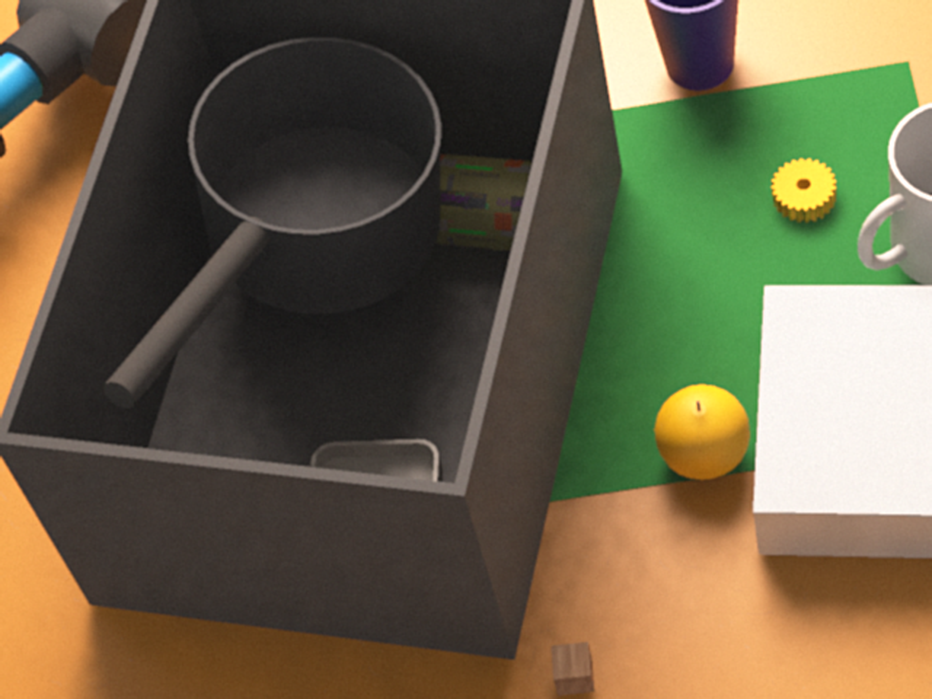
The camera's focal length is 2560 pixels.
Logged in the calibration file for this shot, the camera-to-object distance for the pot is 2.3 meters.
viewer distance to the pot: 2.3 meters.
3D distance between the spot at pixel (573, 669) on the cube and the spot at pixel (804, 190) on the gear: 0.5 meters.
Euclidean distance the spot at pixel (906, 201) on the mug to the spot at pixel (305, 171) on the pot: 0.5 meters.
